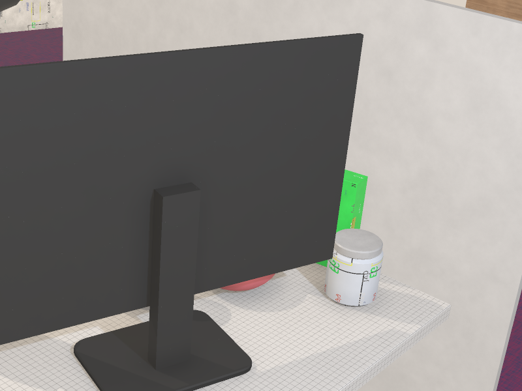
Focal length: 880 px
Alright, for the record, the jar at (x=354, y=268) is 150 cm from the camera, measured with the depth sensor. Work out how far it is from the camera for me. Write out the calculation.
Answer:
Distance from the camera: about 150.0 cm (given)
There's nothing to calculate: the depth is 150.0 cm.
